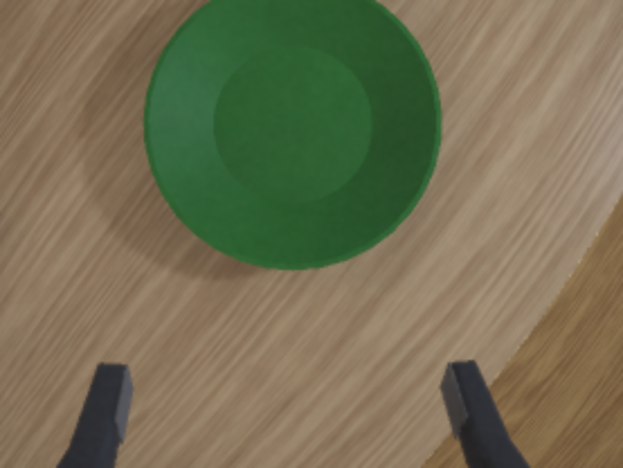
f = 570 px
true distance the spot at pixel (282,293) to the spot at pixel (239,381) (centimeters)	5.3
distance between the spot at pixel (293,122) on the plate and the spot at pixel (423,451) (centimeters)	19.2
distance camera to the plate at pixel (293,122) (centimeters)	29.1
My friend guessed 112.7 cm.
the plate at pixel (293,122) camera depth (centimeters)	29.1
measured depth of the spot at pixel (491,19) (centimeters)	29.5
